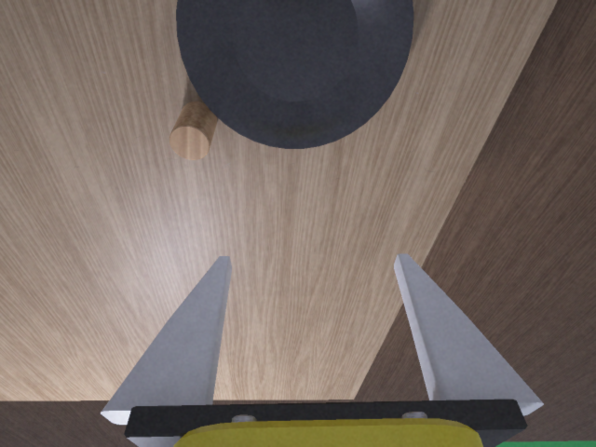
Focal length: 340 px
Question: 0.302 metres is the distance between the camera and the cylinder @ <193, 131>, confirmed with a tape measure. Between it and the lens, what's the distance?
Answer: 0.302 metres

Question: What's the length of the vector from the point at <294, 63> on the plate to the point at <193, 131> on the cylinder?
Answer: 0.109 metres

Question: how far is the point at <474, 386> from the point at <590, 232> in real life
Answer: 2.045 metres

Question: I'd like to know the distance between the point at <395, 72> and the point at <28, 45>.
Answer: 0.317 metres

